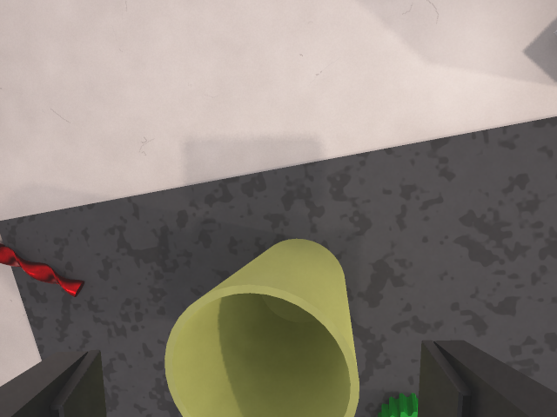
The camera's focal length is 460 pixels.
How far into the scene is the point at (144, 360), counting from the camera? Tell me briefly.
281 mm.
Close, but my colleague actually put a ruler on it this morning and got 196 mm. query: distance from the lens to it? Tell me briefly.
According to the information above, 196 mm.
